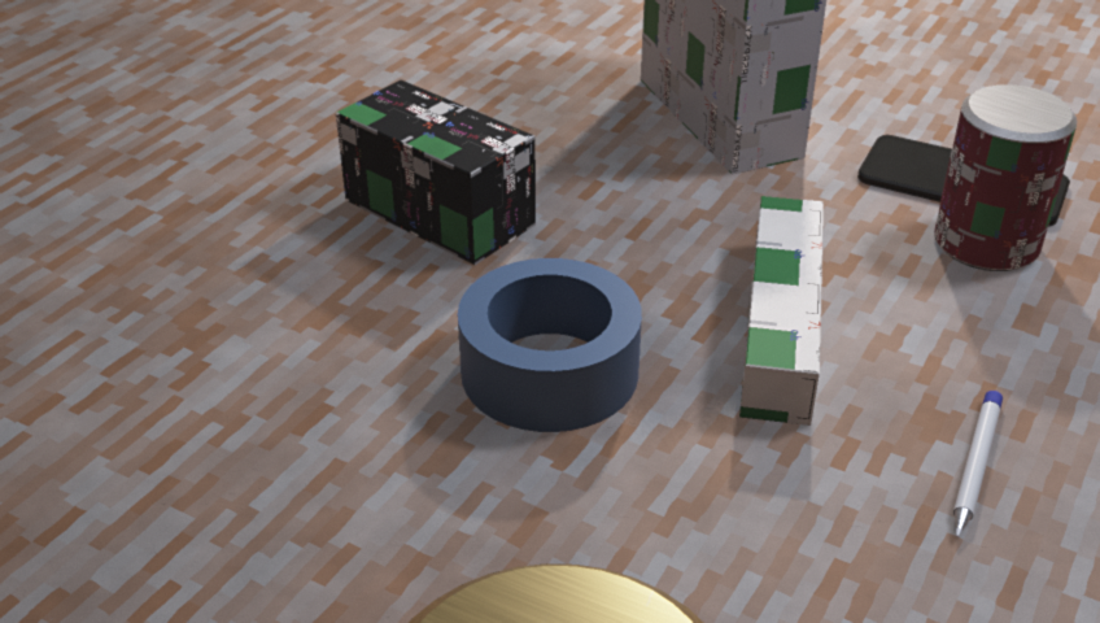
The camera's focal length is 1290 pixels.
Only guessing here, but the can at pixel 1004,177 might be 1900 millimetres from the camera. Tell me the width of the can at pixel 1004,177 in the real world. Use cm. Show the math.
Distance ≈ 86.7 cm
Edge pixels: (948, 164), (1058, 191)
Apparent span = sqrt((1058 - 948)^2 + (191 - 164)^2) = 113 px
True span = distance * apparent span / focal length = 86.7 * 113 / 1290 = 7.6 cm
